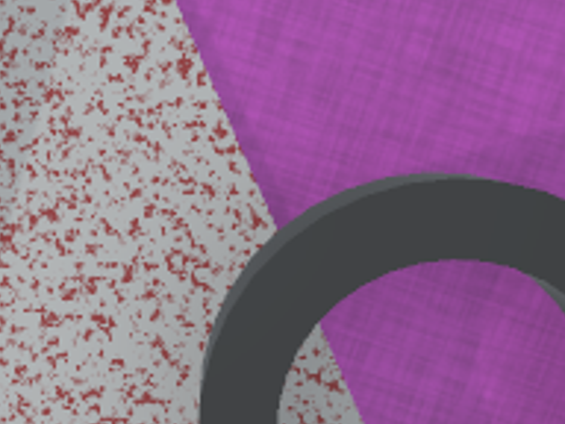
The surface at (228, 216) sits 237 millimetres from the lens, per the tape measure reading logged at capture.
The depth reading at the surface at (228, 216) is 237 millimetres.
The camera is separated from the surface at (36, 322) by 236 millimetres.
